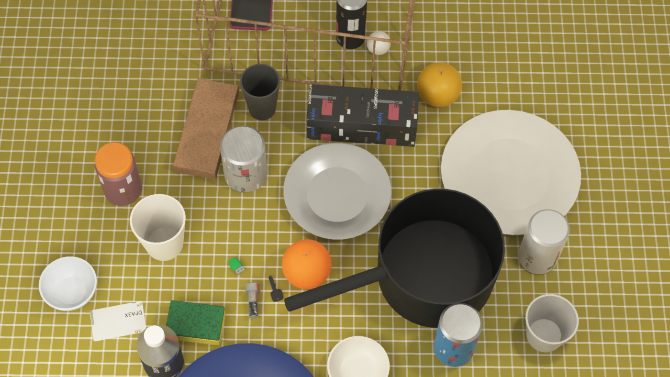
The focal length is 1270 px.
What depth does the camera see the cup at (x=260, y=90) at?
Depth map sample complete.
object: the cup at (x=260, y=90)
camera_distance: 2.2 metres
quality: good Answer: 2.2 metres
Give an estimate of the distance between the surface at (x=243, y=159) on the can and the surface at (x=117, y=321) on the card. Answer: 0.33 metres
